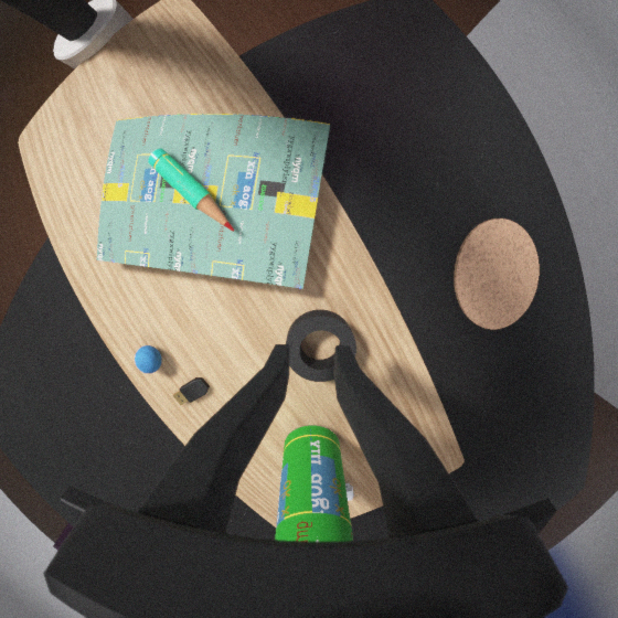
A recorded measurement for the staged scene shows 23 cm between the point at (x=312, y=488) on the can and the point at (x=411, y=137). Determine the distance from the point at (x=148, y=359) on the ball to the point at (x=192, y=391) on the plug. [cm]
4.2 cm
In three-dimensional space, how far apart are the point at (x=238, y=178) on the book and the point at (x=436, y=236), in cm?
13.2 cm
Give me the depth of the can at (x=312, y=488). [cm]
14.7 cm
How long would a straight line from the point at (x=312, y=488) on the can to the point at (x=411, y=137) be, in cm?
23 cm
